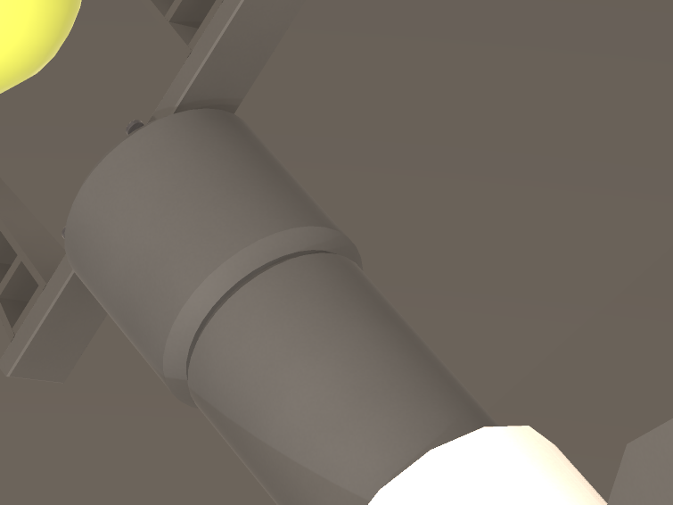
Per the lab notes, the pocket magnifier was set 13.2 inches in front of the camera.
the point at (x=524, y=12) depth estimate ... 110.2 inches
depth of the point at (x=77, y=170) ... 103.2 inches
